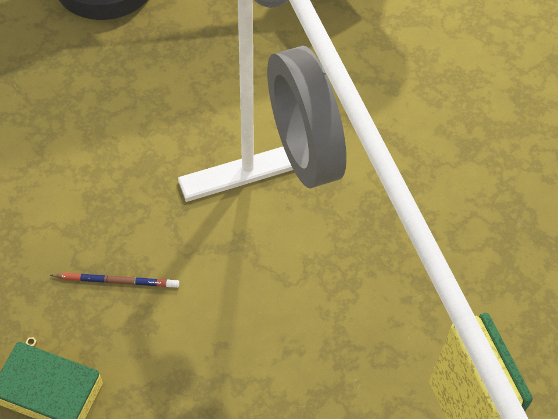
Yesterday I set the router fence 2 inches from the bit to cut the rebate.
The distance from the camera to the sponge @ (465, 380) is 24 inches.
